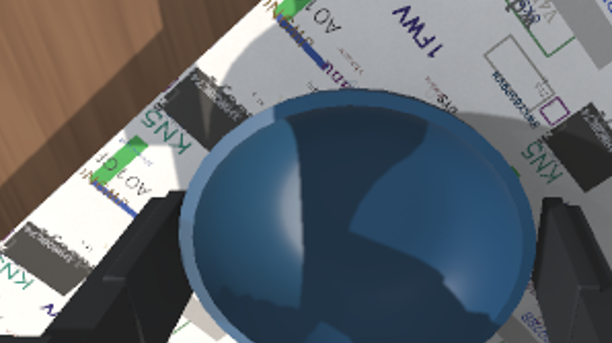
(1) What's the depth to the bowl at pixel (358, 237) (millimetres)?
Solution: Approx. 152 millimeters
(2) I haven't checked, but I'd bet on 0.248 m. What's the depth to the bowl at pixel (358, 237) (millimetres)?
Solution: Approx. 152 millimeters
